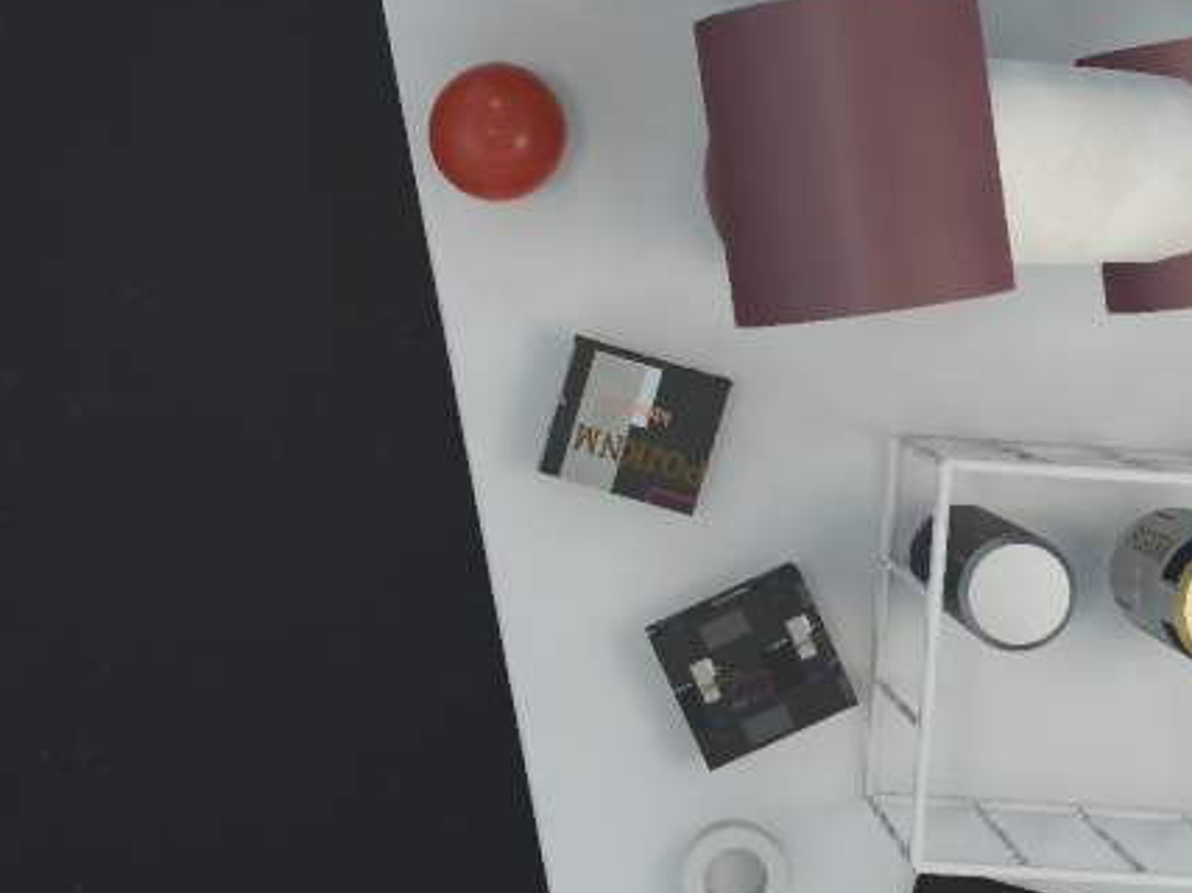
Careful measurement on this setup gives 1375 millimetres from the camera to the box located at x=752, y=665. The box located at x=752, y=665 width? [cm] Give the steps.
Distance ≈ 137.5 cm (from the question)
Edge pixels: (676, 699), (824, 632)
Apparent size = √((824 - 676)² + (699 - 632)²) = 162 px
Focal length ≈ 2390 px
True size = distance × apparent size / focal length = 137.5 × 162 / 2390 = 9.3 cm
